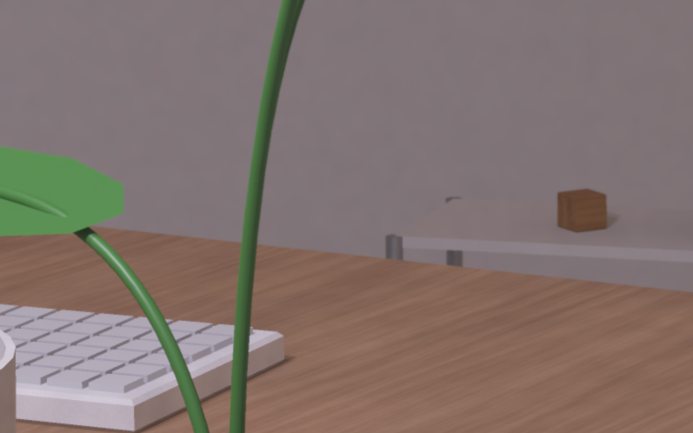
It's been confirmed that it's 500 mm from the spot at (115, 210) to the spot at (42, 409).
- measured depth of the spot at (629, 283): 5071 mm
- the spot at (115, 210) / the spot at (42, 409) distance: 500 mm
